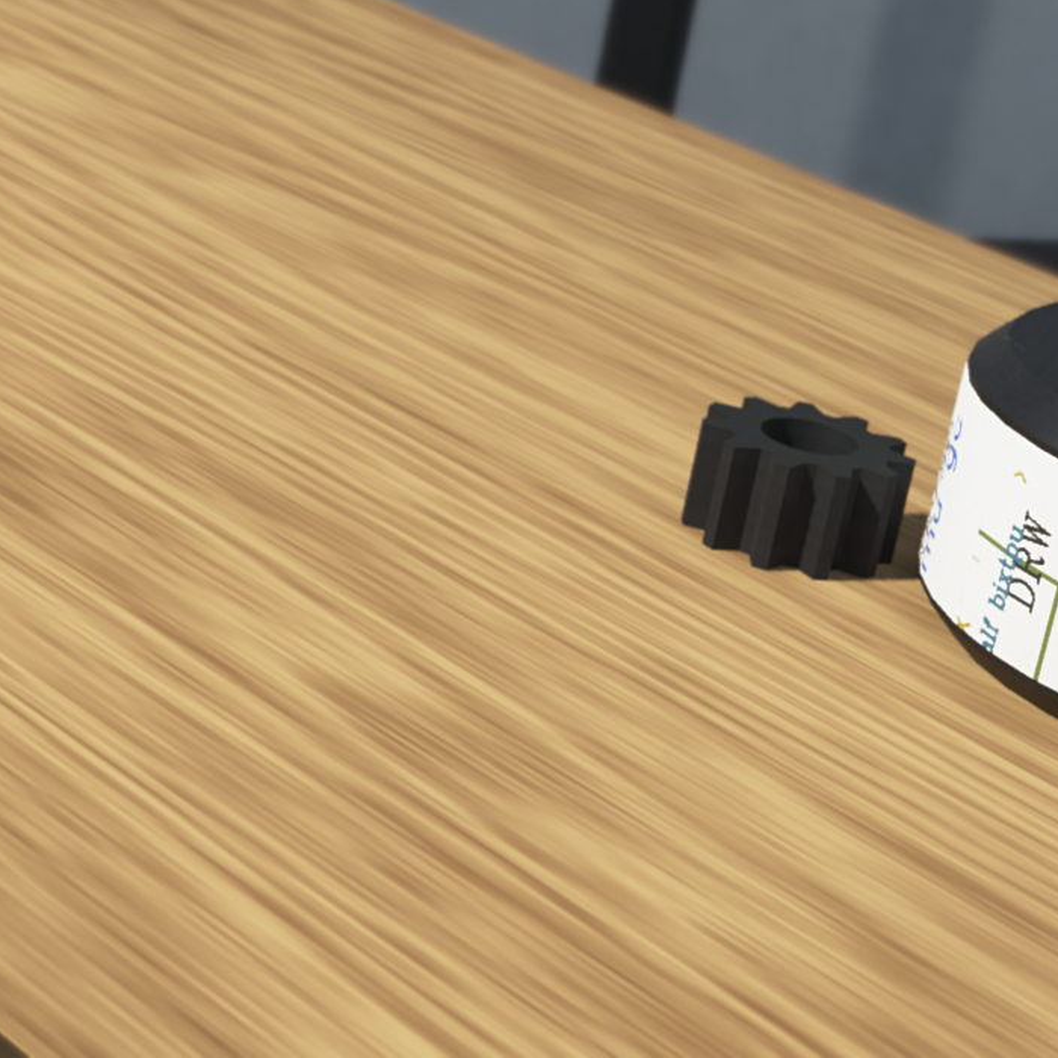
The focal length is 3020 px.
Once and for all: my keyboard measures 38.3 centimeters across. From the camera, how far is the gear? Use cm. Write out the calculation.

Physical span ≈ 2.7 cm
Opposite edges: (693, 465), (903, 512)
Apparent span = √((903 − 693)² + (512 − 465)²) = 215 px
Depth = focal length × physical span / apparent span = 3020 × 2.7 / 215 = 37.9 cm
